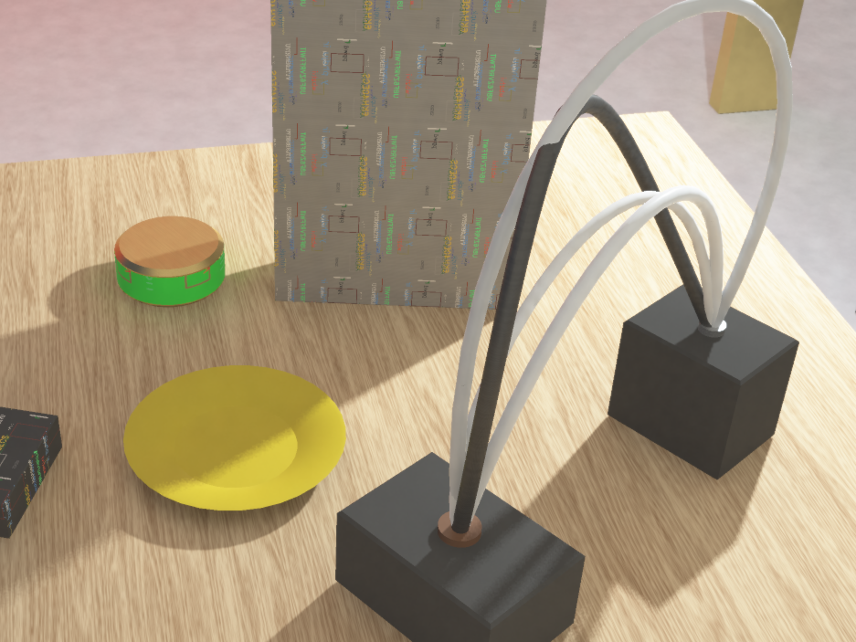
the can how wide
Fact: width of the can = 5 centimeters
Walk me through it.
True size = 5.0 cm, as given
Answer: 5.0 cm
